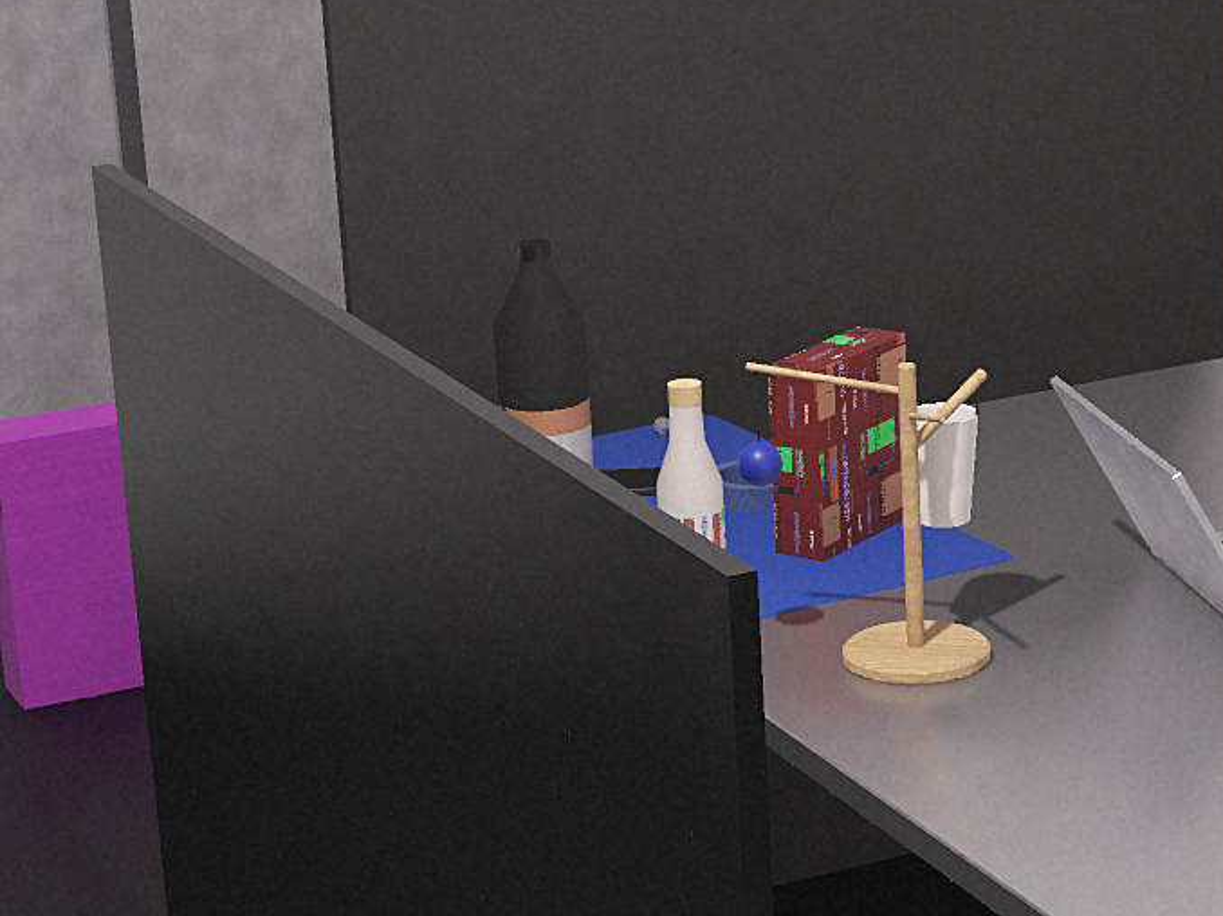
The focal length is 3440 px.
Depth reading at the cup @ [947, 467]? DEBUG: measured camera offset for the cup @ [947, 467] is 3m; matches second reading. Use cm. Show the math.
Distance ≈ 300.0 cm, as given
There's nothing to calculate: the depth is 300.0 cm.
